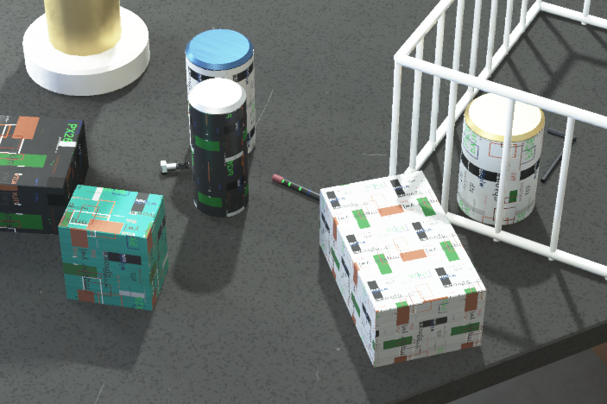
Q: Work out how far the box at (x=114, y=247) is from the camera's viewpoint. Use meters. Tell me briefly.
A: I'd say 1.4 m.
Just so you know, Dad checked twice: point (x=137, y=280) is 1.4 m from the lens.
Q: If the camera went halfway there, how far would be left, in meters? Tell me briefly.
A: That would be 0.7 m.
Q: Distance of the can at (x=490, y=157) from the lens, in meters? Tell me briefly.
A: 1.45 m.
